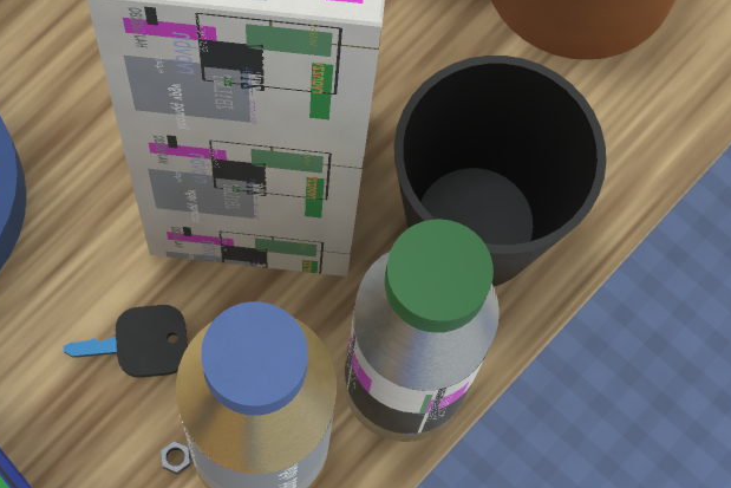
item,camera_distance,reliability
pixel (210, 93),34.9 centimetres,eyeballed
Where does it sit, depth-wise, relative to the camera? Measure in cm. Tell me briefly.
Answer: The scene depth at pixel (210, 93) is 45.6cm.
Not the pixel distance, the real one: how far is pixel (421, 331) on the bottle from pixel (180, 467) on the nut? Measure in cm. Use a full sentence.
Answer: The vector from pixel (421, 331) on the bottle to pixel (180, 467) on the nut has a length of 14.1cm.
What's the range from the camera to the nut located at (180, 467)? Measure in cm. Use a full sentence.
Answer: The distance between the lens and the nut located at (180, 467) is 58.1cm.
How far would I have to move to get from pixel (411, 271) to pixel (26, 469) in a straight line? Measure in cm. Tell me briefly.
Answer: Measured in 3D, the distance from pixel (411, 271) to pixel (26, 469) is 19.2cm.
